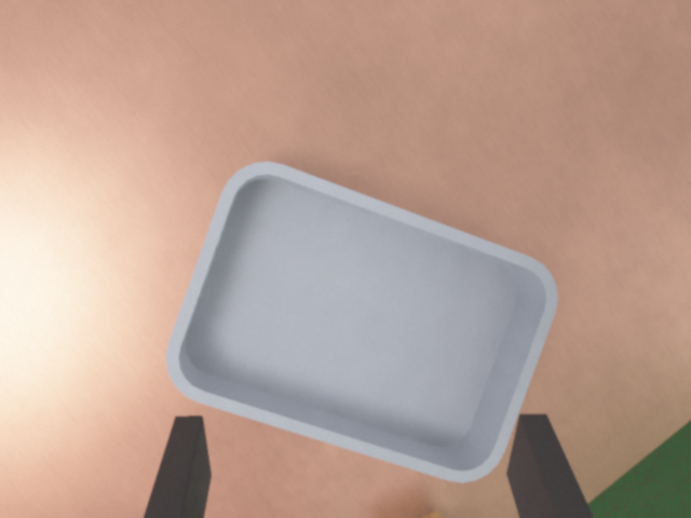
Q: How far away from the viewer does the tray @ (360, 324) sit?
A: 414 mm
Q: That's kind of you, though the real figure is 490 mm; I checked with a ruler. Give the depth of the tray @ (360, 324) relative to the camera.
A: 490 mm
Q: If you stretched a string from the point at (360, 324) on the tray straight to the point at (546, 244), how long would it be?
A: 163 mm
